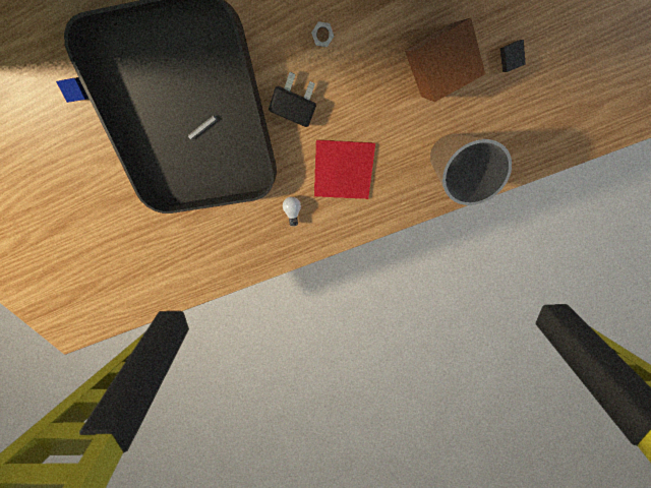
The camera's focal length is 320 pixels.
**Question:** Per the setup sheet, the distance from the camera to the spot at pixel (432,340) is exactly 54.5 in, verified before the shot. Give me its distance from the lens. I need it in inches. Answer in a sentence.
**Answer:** The camera is 54.5 in from the spot at pixel (432,340).

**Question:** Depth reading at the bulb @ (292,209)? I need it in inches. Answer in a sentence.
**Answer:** It's 15.2 in away.

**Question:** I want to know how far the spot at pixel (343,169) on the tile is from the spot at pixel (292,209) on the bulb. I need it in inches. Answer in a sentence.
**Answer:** It comes to 3.1 in.

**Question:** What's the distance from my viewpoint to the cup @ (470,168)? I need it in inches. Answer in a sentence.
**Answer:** That's 14.3 in.

